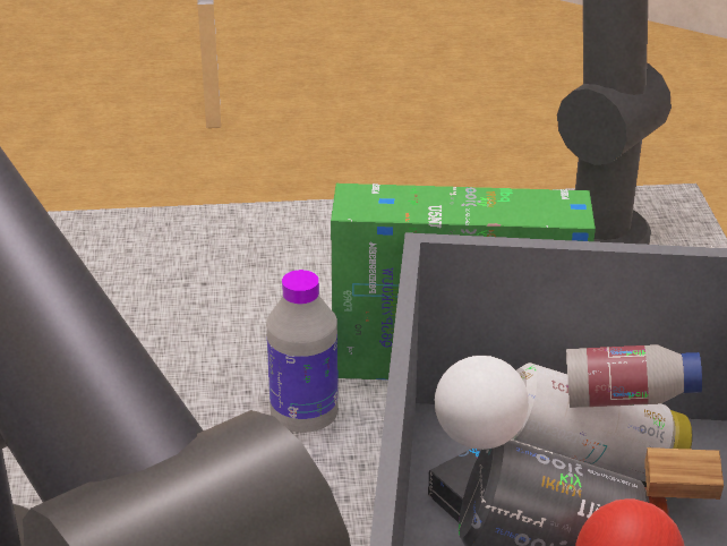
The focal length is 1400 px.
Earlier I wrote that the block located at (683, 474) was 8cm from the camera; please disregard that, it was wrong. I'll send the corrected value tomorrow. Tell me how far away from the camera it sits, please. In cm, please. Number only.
99.5
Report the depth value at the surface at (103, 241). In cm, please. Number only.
142.8
